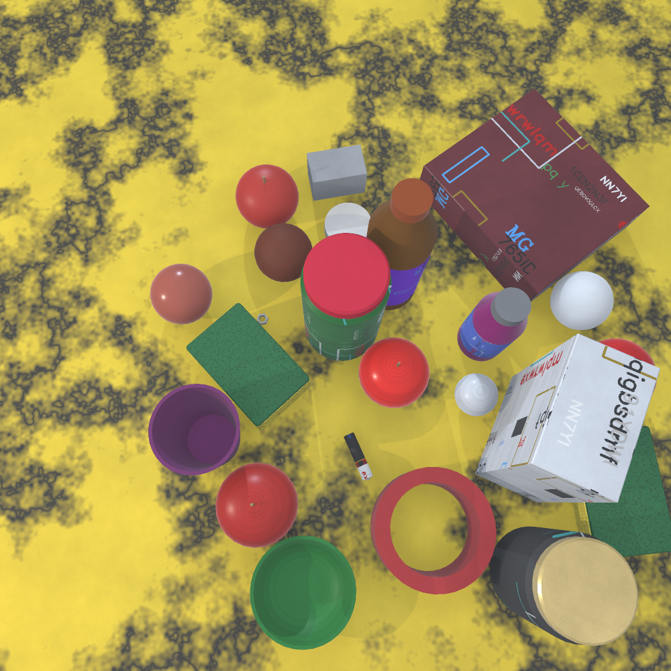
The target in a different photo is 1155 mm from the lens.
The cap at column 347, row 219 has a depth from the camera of 620 mm.
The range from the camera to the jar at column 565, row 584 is 431 mm.
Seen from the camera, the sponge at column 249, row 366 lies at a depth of 554 mm.
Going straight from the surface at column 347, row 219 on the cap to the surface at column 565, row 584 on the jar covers 379 mm.
